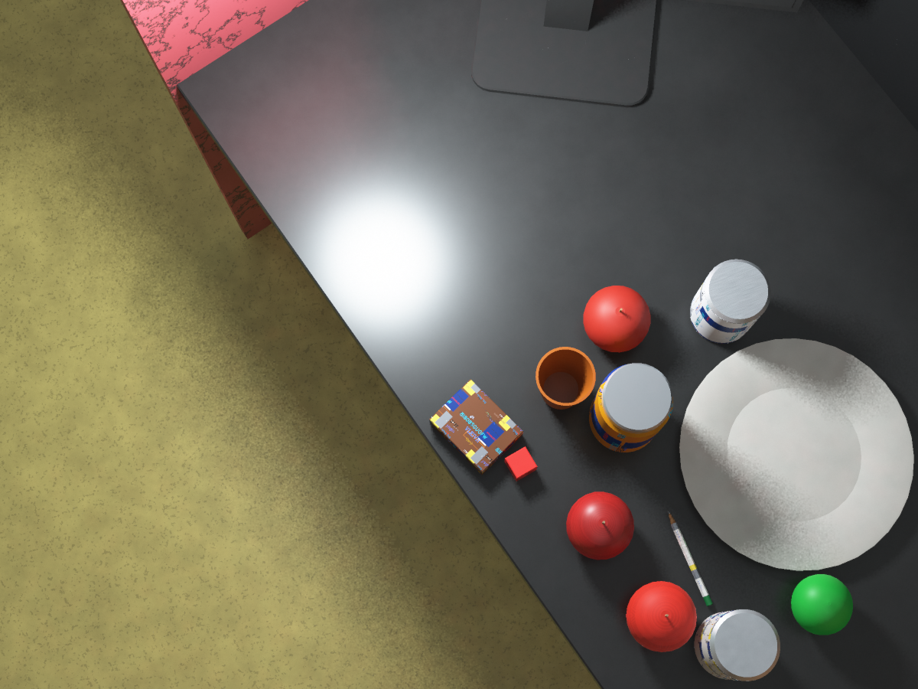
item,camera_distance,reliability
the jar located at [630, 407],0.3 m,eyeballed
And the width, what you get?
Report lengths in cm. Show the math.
Depth ≈ 147.2 cm
Endpoints: (598, 391), (664, 424)
Size in pixels = √((664 − 598)² + (424 − 391)²) = 74 px
Focal length ≈ 1380 px
Physical size = depth × size in pixels / focal length = 147.2 × 74 / 1380 = 7.9 cm
